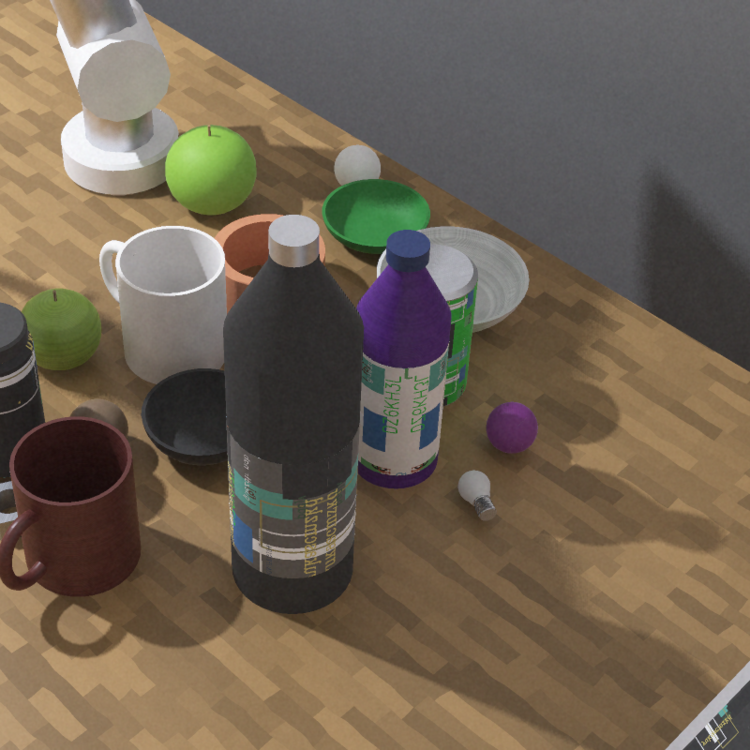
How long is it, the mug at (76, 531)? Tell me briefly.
Looks like 126 mm.

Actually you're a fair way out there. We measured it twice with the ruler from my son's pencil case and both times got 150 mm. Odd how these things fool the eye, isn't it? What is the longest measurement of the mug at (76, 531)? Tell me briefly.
150 mm.

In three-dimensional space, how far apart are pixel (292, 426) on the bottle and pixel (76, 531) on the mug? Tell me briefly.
226 mm

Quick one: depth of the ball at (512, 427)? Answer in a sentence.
That's 1446 mm.

